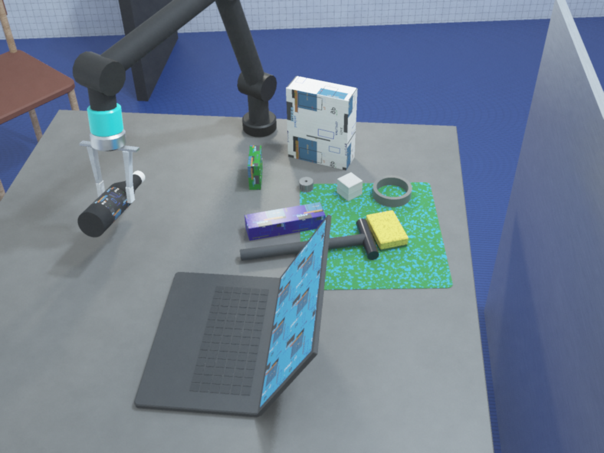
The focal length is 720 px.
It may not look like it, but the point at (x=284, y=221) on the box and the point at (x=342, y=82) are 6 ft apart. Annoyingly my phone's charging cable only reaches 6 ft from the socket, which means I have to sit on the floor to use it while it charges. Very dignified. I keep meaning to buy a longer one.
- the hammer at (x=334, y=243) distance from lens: 5 ft.
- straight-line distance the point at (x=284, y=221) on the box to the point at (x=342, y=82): 6 ft.
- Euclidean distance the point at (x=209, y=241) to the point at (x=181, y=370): 1 ft.
